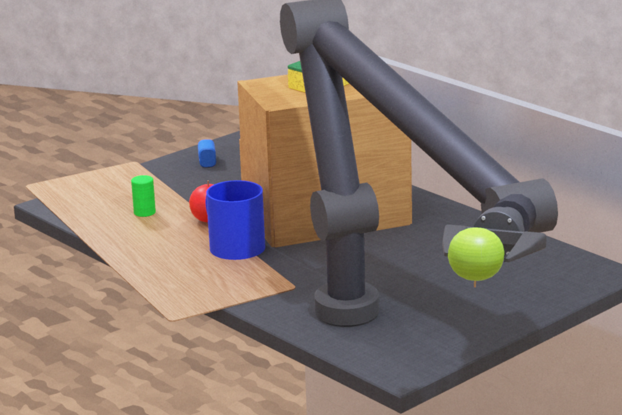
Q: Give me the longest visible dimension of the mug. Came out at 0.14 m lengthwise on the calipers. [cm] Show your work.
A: True size = 14.0 cm, as given
So the length is 14.0 cm.
